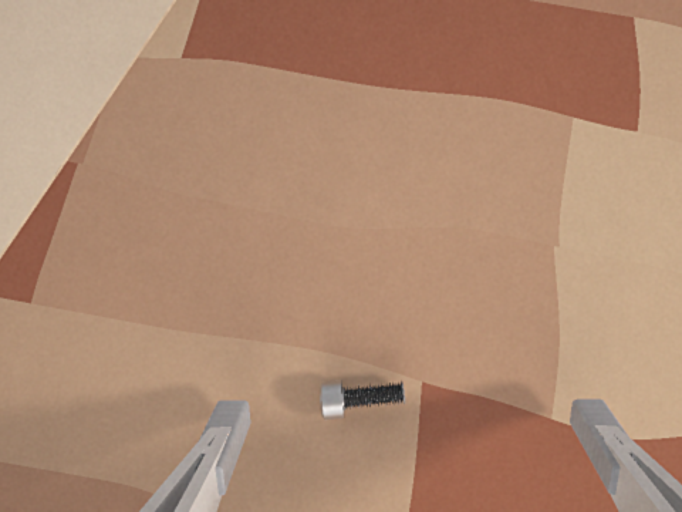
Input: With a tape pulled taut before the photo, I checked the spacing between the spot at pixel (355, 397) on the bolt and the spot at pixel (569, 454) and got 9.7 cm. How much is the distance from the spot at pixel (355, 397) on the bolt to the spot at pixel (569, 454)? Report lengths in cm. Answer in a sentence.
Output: It's 9.7 cm, as stated.
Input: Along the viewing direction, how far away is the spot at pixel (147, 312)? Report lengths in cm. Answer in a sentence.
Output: It's 25.2 cm away.
